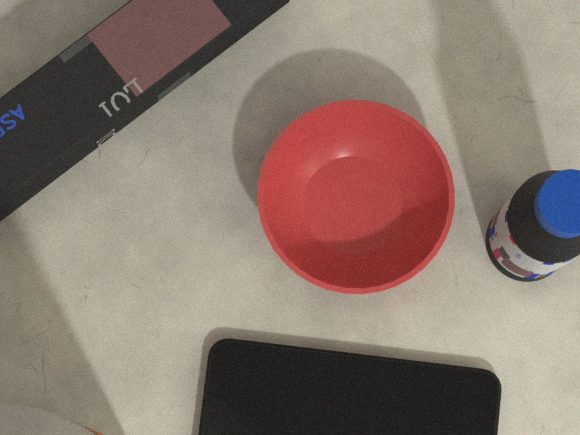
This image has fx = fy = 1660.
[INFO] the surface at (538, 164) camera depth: 35.1 in.
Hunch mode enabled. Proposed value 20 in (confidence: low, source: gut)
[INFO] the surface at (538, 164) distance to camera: 35.1 in.
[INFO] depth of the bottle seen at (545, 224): 30.2 in.
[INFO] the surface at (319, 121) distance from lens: 34.2 in.
